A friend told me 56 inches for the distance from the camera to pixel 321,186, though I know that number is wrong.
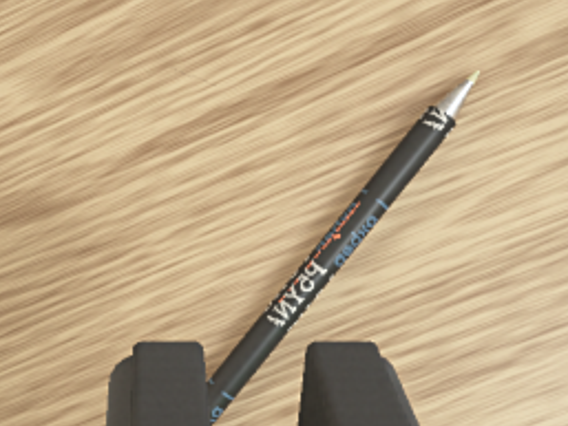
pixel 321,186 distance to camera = 8 inches
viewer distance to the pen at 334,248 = 8 inches
